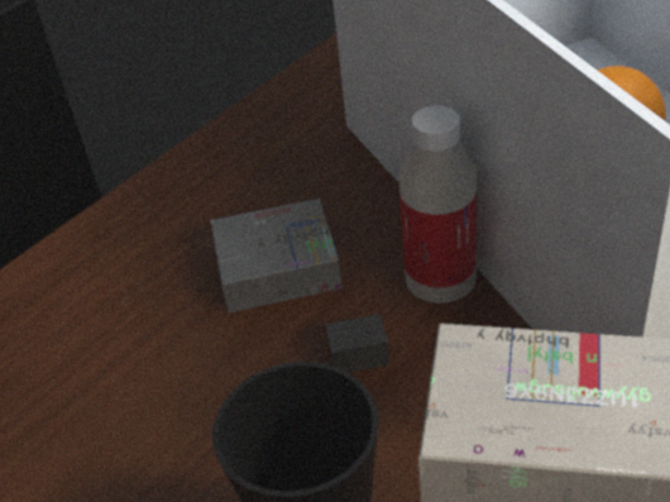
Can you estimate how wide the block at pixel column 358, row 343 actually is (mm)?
38
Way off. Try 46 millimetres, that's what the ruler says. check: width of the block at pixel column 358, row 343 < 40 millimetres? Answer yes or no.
no
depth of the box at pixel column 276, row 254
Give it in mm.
854
